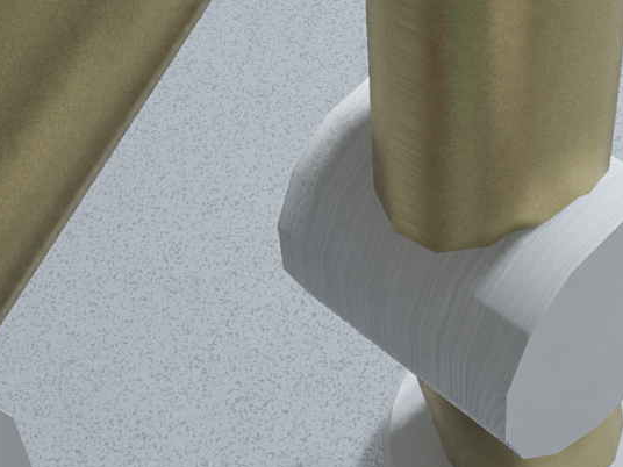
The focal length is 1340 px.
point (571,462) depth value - 53.1 centimetres
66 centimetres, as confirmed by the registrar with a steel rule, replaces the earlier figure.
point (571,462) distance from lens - 66 centimetres
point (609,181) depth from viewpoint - 53 centimetres
